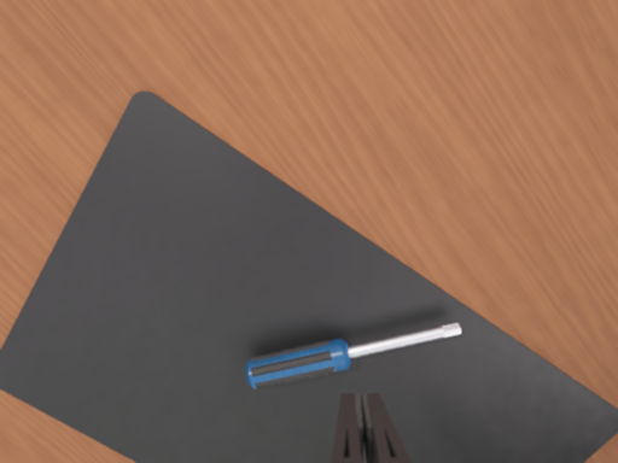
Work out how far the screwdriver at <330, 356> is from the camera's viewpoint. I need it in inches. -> 9
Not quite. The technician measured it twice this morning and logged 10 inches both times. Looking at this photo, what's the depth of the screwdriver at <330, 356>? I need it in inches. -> 10
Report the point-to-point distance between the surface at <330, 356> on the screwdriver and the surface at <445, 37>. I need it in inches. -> 8
